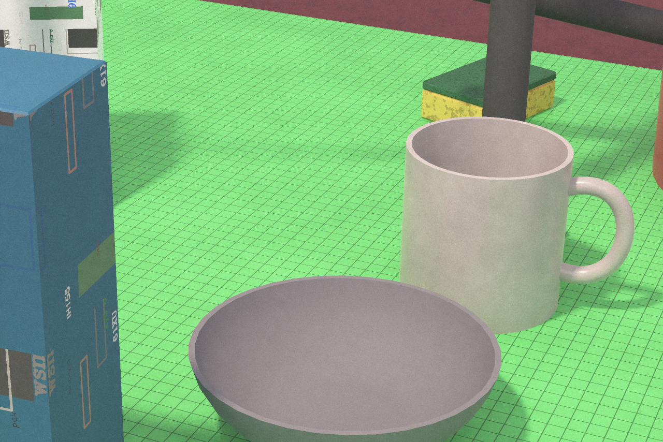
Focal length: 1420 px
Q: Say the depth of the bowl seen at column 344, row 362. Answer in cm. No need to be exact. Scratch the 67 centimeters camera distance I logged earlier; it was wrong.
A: 72 centimeters.
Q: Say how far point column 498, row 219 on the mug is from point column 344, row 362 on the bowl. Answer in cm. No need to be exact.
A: 11 centimeters.
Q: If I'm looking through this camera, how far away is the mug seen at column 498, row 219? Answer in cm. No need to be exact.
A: 73 centimeters.
